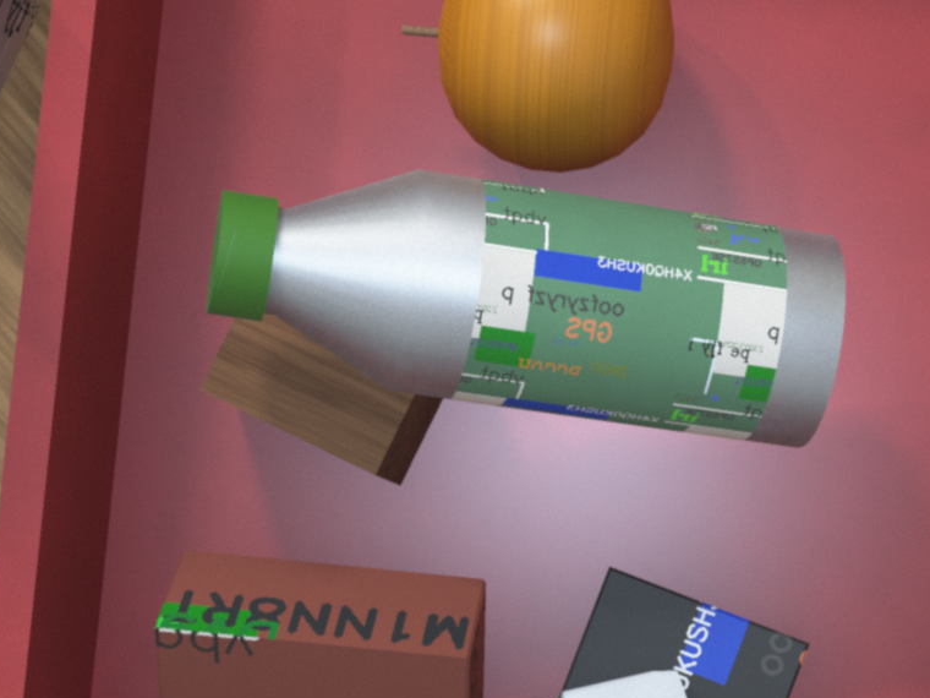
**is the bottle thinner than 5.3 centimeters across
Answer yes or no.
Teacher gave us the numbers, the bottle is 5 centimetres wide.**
yes

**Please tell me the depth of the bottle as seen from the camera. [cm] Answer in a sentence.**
It's 61.4 centimeters away.

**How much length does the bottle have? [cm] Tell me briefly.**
14.3 centimeters.

